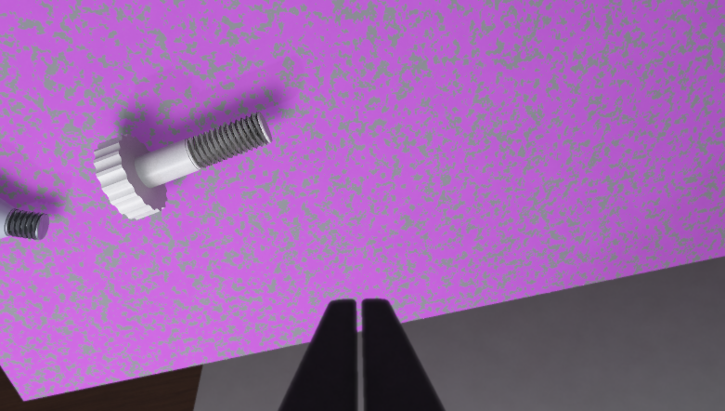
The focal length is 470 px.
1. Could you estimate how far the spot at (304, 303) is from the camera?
Close to 36.4 centimetres.
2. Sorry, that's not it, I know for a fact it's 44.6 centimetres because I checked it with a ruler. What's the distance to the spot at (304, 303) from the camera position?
I'll go with the given 44.6 centimetres.
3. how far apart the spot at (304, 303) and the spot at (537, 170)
24.8 centimetres
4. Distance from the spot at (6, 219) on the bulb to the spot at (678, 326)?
It comes to 111.4 centimetres.
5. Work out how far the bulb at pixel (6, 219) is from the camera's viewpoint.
The camera is 34 centimetres from the bulb at pixel (6, 219).
